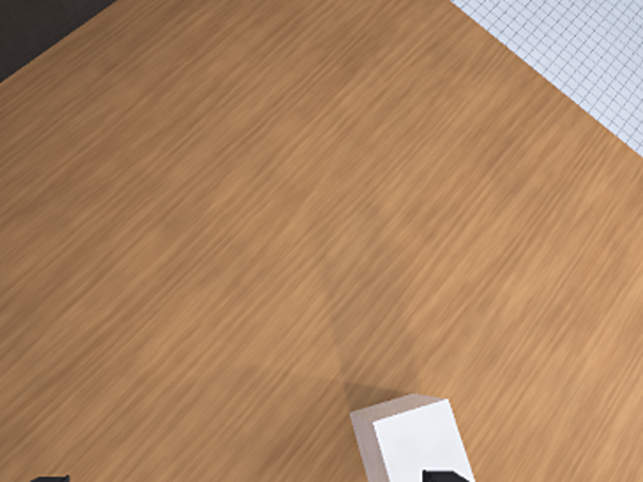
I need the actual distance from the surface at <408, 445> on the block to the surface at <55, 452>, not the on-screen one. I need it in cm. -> Straight line: 26.4 centimetres.
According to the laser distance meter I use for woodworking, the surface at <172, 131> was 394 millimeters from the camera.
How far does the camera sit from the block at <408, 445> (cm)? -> 30.5 centimetres.
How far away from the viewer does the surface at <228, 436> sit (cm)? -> It's 33.3 centimetres away.
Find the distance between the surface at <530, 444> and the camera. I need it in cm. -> The camera is 38.8 centimetres from the surface at <530, 444>.
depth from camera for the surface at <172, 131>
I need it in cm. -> The depth is 39.4 centimetres.
